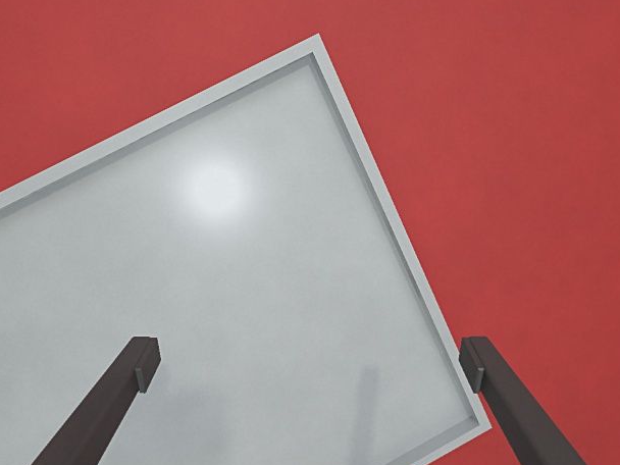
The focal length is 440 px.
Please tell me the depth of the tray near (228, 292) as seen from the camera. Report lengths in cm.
About 24 cm from the camera.
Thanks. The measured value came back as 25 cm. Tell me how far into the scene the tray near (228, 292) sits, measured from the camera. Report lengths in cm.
According to the information above, 25 cm.
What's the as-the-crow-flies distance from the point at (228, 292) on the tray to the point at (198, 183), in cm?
It comes to 6 cm.
